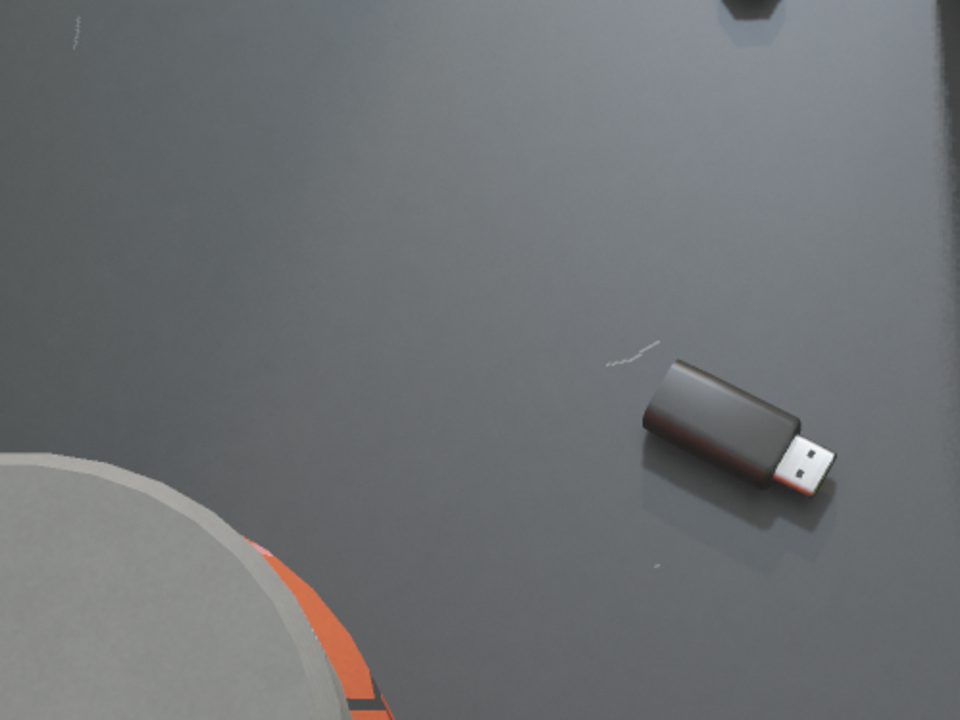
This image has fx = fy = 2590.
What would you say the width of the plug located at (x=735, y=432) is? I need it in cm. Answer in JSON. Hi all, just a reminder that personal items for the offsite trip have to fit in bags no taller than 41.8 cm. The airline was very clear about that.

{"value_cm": 1.2}

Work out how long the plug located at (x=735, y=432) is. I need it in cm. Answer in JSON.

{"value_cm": 2.8}

